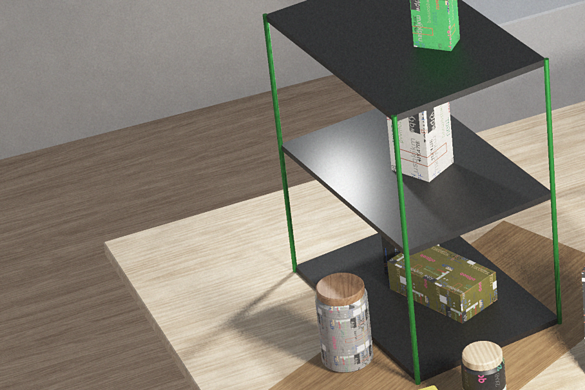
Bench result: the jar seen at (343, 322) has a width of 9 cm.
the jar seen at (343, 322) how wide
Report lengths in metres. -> 0.09m
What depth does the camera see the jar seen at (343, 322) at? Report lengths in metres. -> 4.54m
